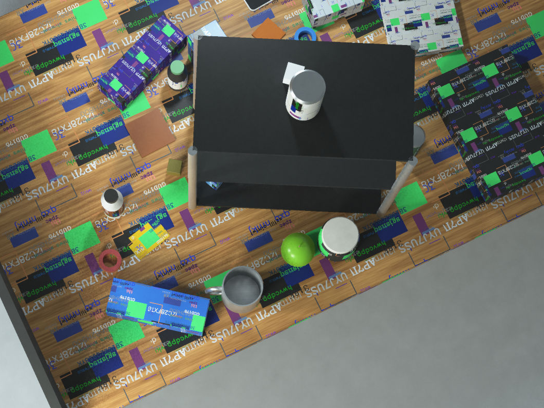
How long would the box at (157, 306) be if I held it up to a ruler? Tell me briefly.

It's about 0.21 meters long.

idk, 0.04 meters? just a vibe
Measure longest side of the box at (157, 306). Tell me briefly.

around 0.21 meters

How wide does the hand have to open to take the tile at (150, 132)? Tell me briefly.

Close to 0.08 meters.

